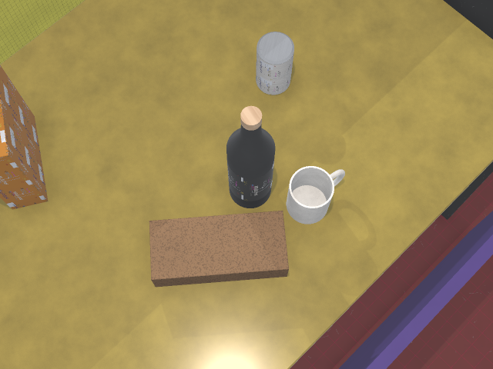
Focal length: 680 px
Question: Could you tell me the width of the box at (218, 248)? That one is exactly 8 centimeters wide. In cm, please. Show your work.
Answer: Real span ≈ 8.0 cm (from the question)
There's nothing to calculate: the width is 8.0 cm.
